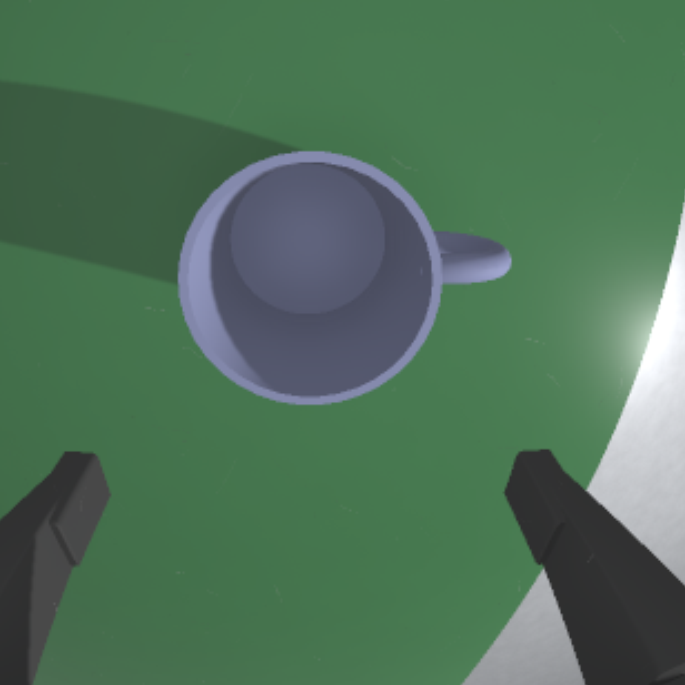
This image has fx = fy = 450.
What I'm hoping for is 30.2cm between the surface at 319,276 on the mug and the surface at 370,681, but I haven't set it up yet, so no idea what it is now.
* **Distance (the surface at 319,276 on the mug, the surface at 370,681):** 41.8cm
